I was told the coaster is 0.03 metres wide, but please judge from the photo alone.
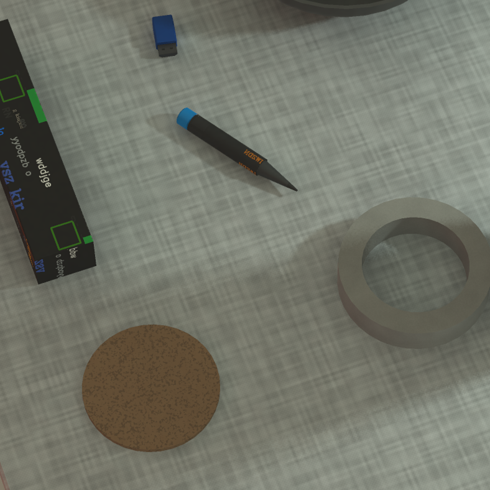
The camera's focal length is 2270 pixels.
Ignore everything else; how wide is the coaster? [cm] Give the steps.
Distance ≈ 157.4 cm
Endpoints: (82, 388), (219, 388)
Size in the image = 219 - 82 = 137 px
Physical size = distance × size in the image / focal length = 157.4 × 137 / 2270 = 9.5 cm
